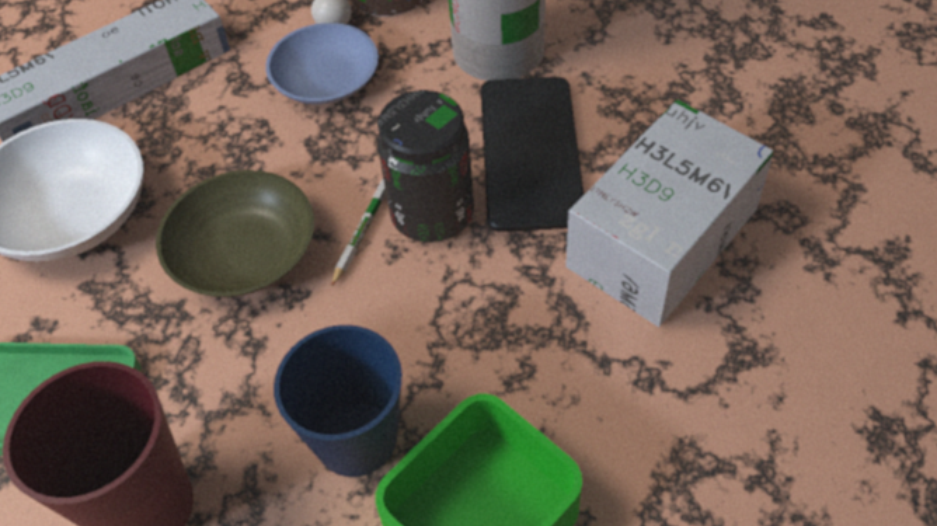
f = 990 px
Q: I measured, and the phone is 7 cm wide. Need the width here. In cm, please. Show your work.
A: True size ≈ 7.0 cm (from the question)
No estimate is needed, so the answer is 7.0 cm.
